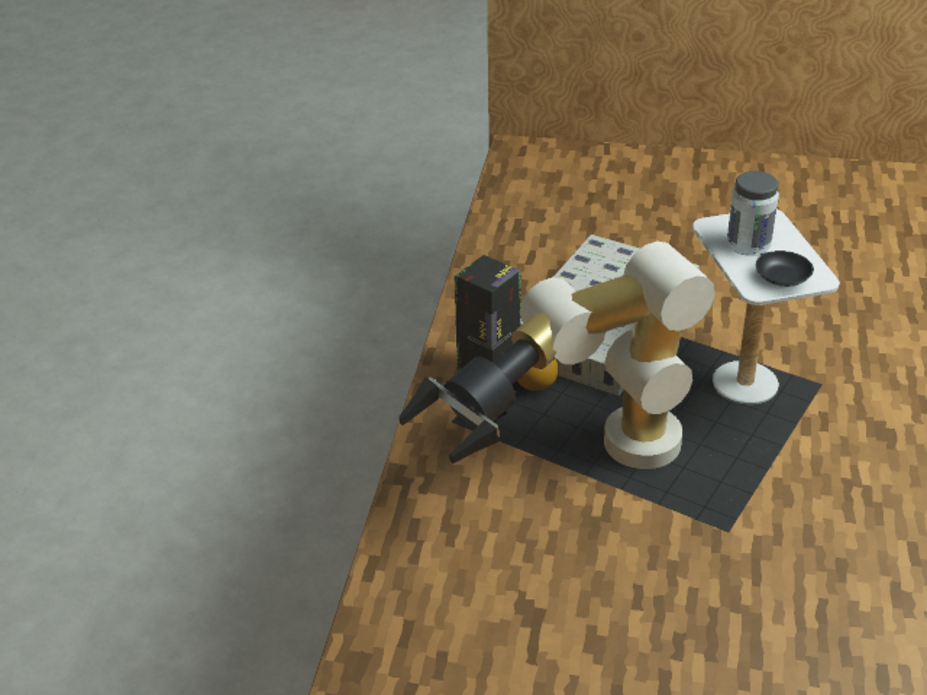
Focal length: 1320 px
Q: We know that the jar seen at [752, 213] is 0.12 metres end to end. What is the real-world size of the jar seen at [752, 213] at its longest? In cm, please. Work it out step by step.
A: Real span = 12.0 cm, as given
So the length is 12.0 cm.
